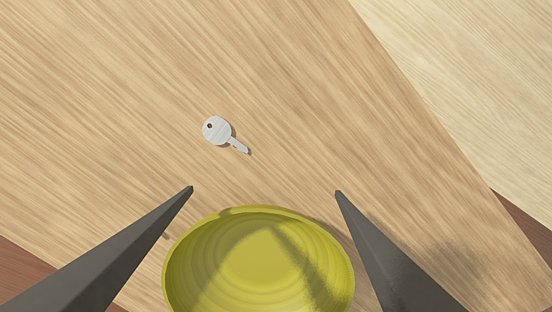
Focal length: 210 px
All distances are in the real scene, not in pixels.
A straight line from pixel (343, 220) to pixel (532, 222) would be 18 centimetres long.
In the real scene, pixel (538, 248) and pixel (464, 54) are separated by 86 centimetres, point to point.
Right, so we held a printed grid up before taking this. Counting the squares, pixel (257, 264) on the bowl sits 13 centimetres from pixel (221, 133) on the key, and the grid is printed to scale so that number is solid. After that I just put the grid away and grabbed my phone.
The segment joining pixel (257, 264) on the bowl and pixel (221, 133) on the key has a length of 13 centimetres.
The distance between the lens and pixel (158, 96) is 16 centimetres.
